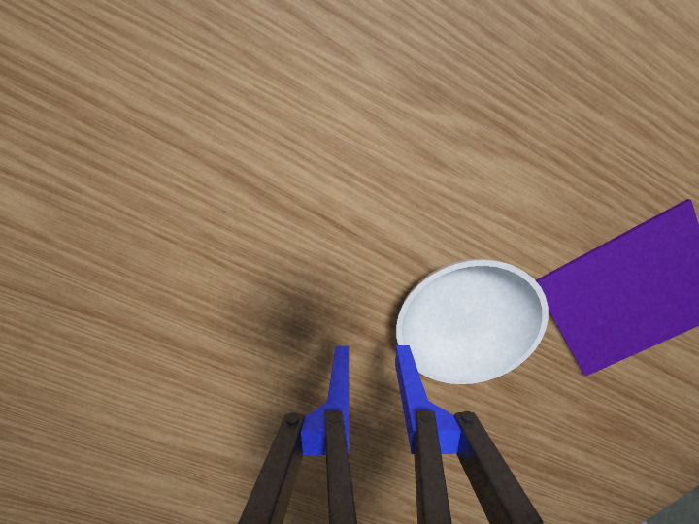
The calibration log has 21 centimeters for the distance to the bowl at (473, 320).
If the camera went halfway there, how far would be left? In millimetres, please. 105 millimetres
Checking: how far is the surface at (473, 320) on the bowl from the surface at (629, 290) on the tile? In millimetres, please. ~90 millimetres
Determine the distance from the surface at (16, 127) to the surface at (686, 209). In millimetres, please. ~337 millimetres
